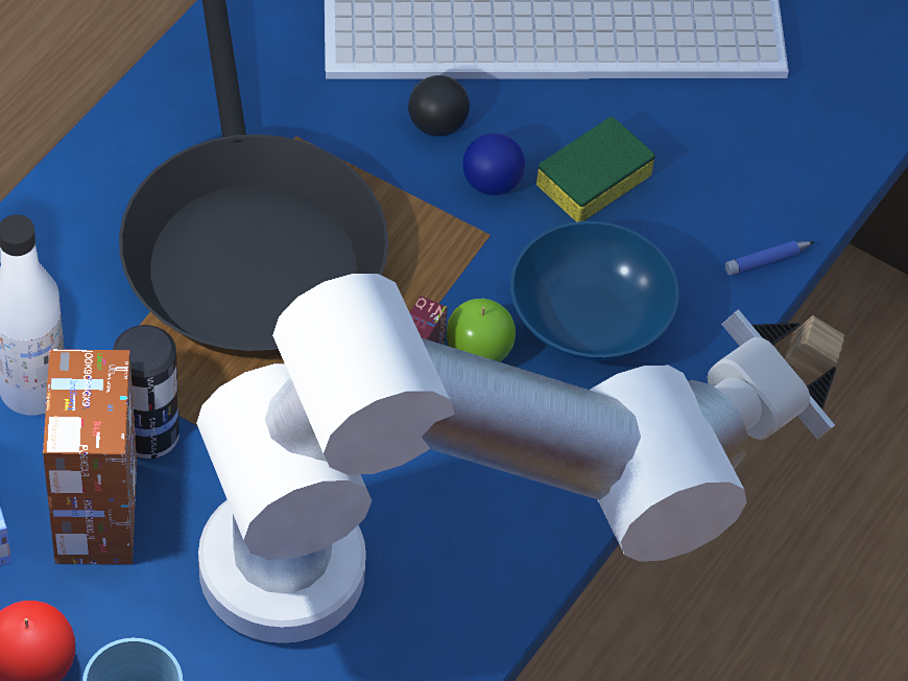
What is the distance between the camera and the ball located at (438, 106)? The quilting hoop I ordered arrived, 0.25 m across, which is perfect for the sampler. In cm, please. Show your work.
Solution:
Real span ≈ 5.4 cm
Endpoints: (417, 127), (459, 85)
Span in the image = √((459 - 417)² + (127 - 85)²) = 59 px
Focal length ≈ 2960 px
Depth = focal length · real span / span in the image = 2960 · 5.4 / 59 = 270.9 cm
